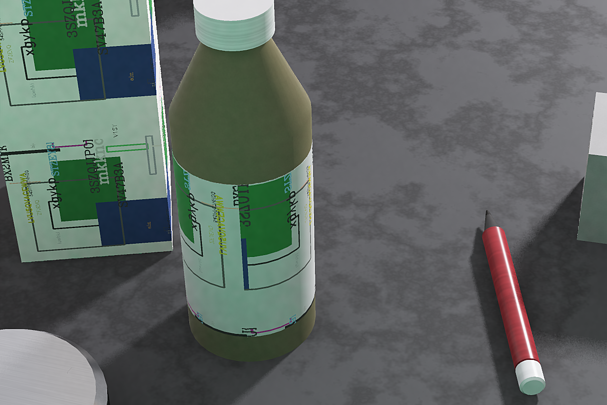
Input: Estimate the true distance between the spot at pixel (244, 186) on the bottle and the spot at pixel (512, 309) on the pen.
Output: about 14.2 cm
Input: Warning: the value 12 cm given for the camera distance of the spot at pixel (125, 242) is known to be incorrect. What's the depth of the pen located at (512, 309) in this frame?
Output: about 58.9 cm
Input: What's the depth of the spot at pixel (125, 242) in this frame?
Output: about 63.3 cm
